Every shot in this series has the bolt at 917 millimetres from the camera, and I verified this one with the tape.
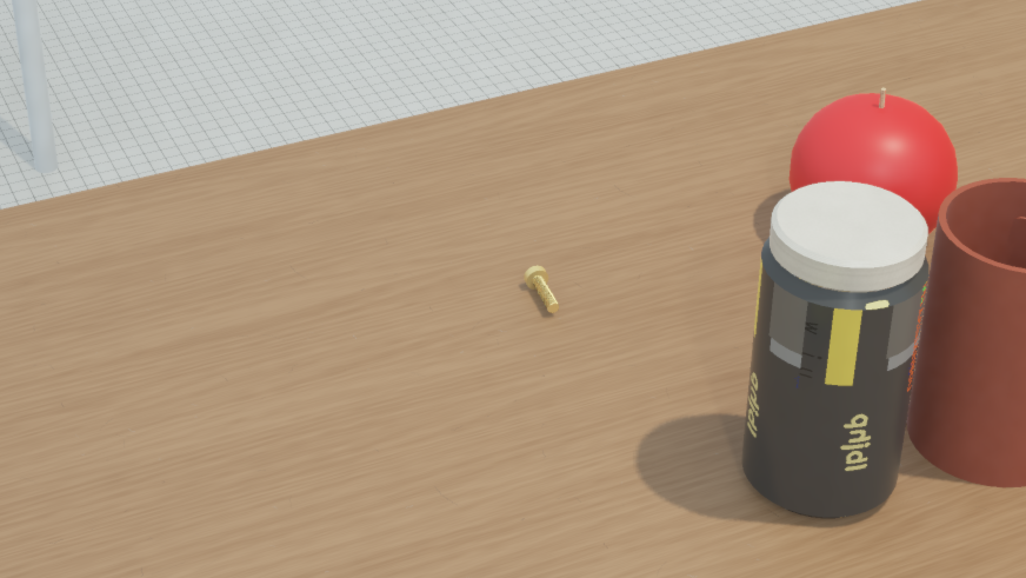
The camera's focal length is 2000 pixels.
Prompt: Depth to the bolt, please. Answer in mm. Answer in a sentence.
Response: The depth of the bolt is 917 millimetres.

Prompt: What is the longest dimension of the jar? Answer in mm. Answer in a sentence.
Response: The overall length of the jar works out to 133 millimetres.

